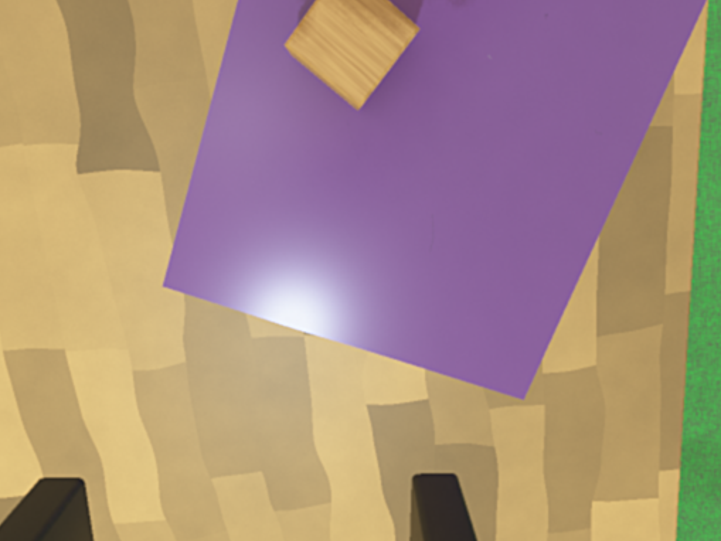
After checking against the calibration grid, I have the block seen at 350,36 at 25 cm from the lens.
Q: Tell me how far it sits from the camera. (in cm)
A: 25 cm.
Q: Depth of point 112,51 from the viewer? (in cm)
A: The camera is 28.8 cm from point 112,51.
